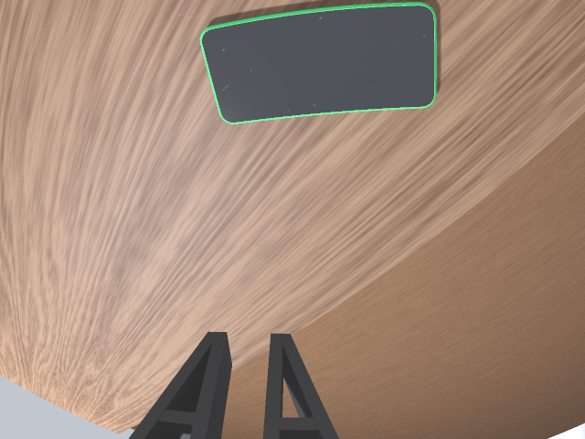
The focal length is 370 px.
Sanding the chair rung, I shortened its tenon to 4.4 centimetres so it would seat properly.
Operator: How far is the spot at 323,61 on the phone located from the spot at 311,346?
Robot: ~164 centimetres
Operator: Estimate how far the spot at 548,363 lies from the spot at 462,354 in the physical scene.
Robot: ~69.6 centimetres
